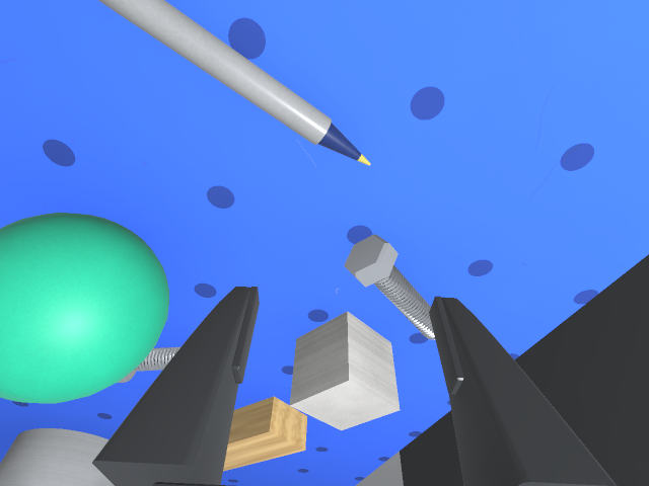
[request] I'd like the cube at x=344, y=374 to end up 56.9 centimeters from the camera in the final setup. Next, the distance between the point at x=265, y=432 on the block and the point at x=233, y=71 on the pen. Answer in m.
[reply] 0.213 metres
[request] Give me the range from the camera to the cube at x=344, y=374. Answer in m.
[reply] 0.161 metres
